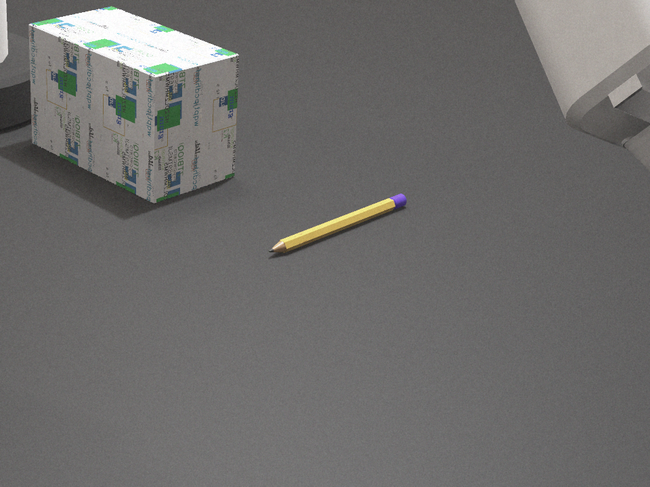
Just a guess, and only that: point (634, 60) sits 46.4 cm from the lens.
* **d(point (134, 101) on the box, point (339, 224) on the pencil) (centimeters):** 13.7
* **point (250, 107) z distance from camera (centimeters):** 96.9
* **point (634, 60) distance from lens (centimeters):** 42
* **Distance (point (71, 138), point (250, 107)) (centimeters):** 15.7
